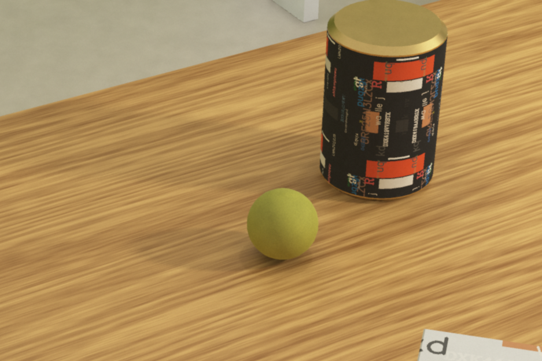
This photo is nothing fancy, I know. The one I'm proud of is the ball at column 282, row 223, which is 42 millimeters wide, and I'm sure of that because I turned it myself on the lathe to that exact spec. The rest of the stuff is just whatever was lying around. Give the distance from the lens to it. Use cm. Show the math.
True size ≈ 4.2 cm (from the question)
Edges: (247, 224), (317, 224)
Size in the image = 317 - 247 = 70 px
Focal length ≈ 1500 px
Distance = focal length · true size / size in the image = 1500 · 4.2 / 70 = 90.0 cm
